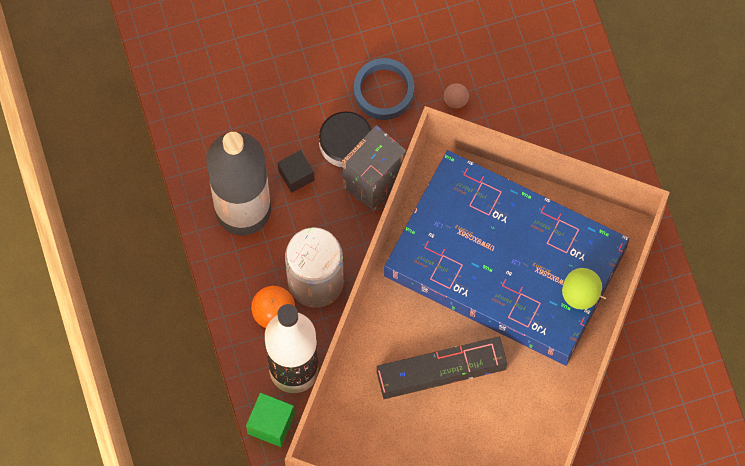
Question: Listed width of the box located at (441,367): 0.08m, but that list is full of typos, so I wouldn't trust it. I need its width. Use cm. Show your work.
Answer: Distance from the camera ≈ 436.8 cm
Endpoints: (437, 351), (445, 383)
Apparent size = √((445 − 437)² + (383 − 351)²) = 33 px
Focal length ≈ 2850 px
Physical size = distance from the camera × apparent size ÷ focal length = 436.8 × 33 ÷ 2850 = 5.1 cm
